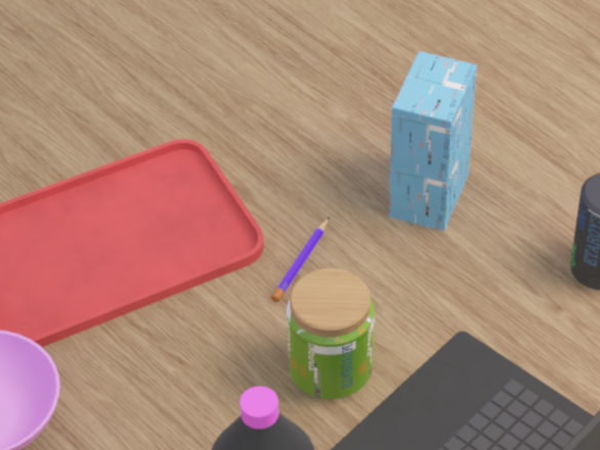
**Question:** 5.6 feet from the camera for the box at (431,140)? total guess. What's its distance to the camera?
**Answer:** Depth: 6.1 feet.

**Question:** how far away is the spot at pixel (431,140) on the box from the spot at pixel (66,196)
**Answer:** The distance is about 1.4 feet.

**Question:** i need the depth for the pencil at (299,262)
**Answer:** About 6.3 feet.

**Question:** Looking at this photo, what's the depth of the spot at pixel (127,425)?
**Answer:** 5.8 feet from the camera.

